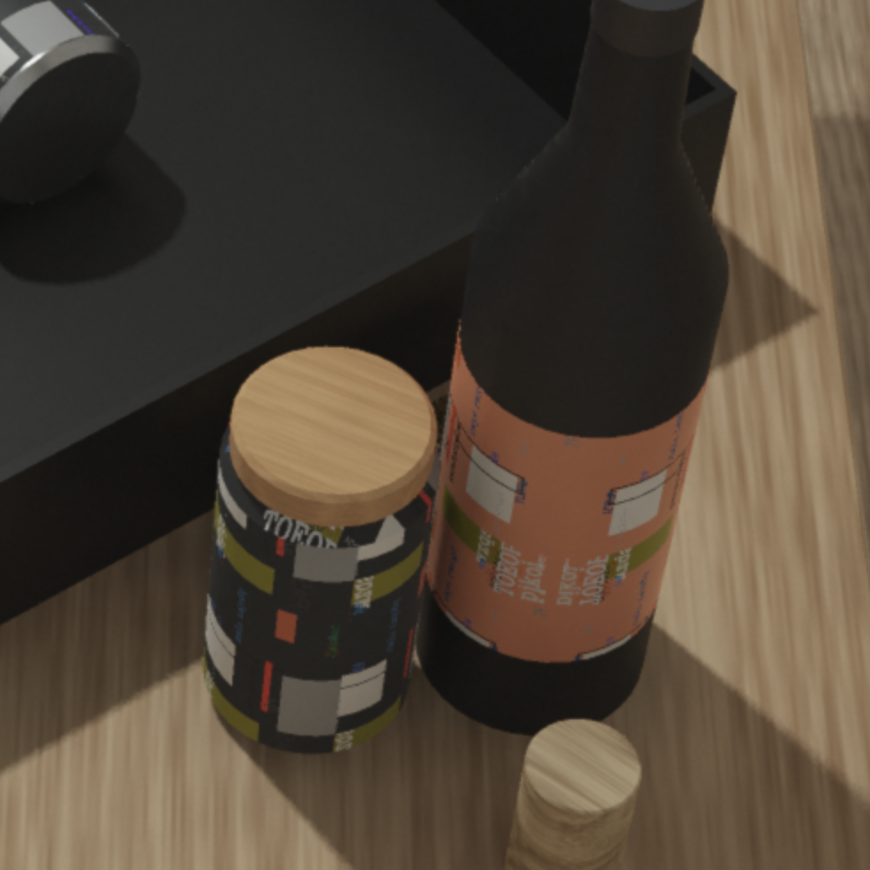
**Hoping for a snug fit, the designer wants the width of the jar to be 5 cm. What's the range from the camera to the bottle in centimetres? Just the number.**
113.8

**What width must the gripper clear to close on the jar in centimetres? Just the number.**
6.5

